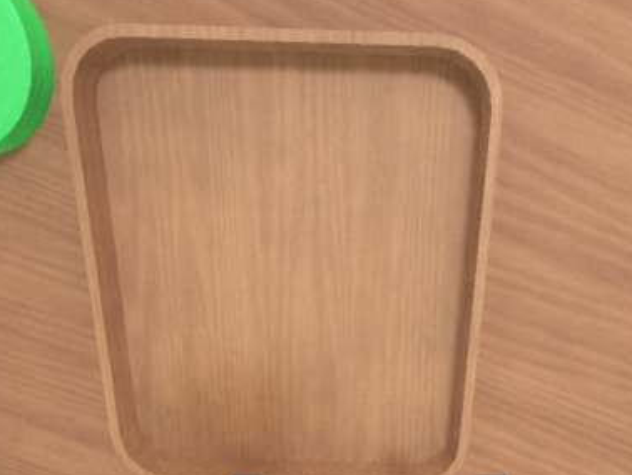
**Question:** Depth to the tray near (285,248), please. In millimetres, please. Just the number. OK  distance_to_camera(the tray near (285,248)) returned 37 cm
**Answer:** 370

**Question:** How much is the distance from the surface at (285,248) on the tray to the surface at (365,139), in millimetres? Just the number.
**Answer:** 94

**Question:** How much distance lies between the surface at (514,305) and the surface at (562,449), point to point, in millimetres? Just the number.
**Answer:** 135

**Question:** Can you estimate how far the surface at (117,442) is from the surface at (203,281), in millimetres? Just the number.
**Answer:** 140

